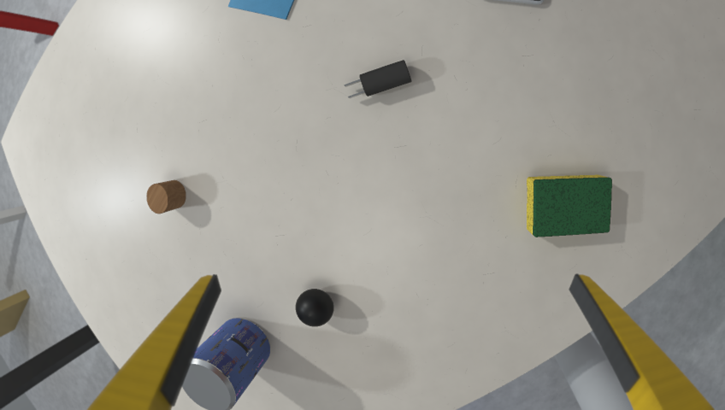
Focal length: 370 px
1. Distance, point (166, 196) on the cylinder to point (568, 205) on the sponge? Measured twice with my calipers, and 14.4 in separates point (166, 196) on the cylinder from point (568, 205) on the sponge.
14.4 in.
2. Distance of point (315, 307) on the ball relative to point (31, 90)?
21.3 in.
